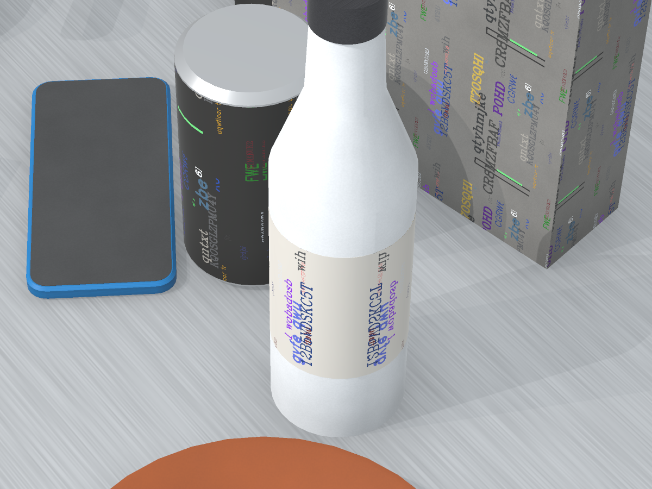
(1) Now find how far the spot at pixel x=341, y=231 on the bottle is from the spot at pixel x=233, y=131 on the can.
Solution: 100 mm
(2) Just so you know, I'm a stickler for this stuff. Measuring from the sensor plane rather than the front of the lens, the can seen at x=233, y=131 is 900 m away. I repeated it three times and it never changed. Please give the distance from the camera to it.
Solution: It looks closer to 903 mm, so I'd double-check that 900 m.
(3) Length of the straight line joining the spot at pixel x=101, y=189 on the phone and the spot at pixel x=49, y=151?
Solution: 37 mm
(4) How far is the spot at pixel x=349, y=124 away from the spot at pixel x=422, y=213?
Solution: 218 mm
